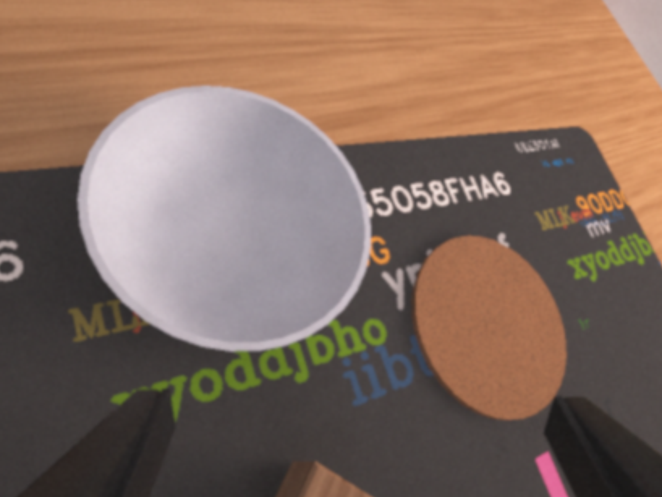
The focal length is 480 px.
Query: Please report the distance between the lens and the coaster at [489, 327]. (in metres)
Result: 0.261 meters
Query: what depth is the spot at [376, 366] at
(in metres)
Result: 0.23 meters
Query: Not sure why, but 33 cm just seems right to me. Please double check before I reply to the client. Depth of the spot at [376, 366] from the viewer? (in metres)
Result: 0.23 meters
